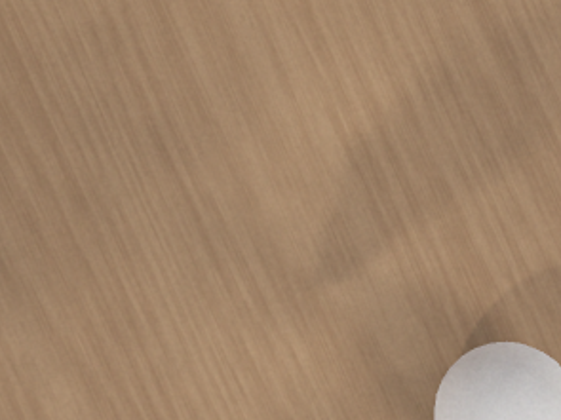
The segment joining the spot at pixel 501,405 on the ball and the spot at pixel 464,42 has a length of 109 mm.
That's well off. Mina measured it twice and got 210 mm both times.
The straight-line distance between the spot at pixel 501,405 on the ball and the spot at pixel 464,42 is 210 mm.
